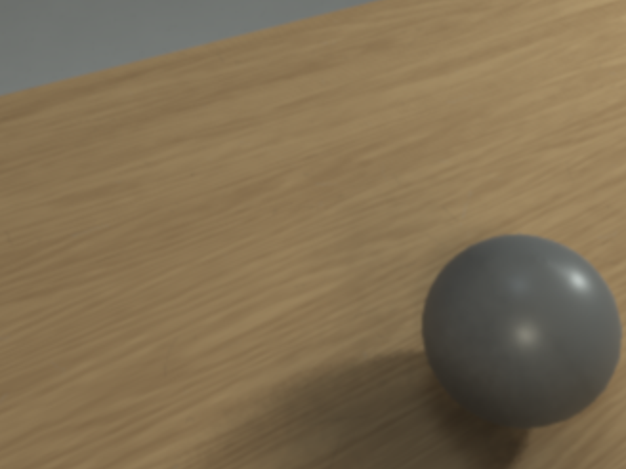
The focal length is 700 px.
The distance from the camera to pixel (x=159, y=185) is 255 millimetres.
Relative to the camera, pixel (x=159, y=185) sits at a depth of 255 millimetres.
